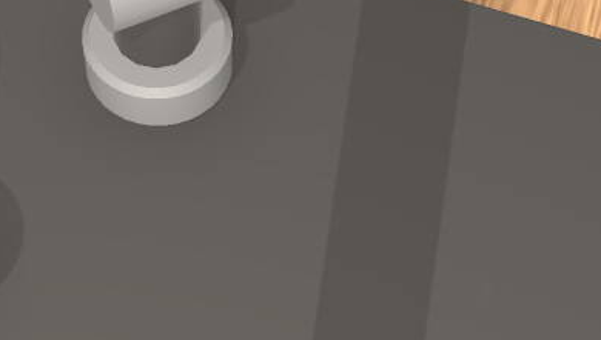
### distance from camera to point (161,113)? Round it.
34 inches.

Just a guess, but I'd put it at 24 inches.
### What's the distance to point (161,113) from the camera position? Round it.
34 inches.

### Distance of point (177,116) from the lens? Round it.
34 inches.

